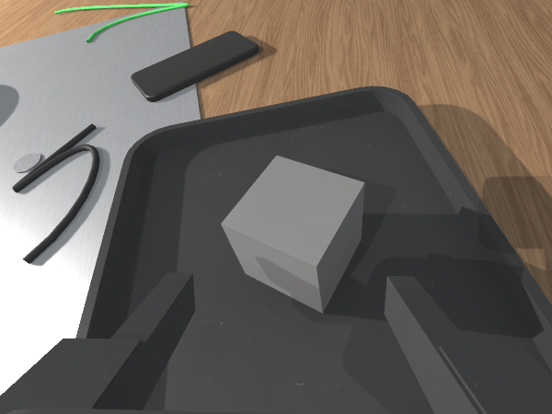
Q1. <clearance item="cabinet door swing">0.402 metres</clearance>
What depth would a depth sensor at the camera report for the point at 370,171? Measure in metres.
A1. 0.24 metres

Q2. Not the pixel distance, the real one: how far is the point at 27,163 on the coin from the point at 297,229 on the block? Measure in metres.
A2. 0.298 metres

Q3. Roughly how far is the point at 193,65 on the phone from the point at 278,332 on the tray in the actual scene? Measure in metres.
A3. 0.313 metres

